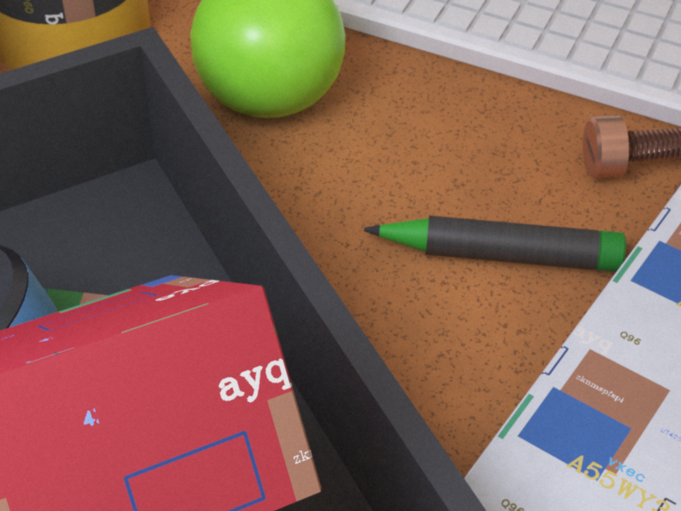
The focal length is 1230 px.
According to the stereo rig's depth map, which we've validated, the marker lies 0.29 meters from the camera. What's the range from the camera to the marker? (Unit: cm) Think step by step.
Depth = 29.0 cm (as stated)
Answer: 29.0 cm
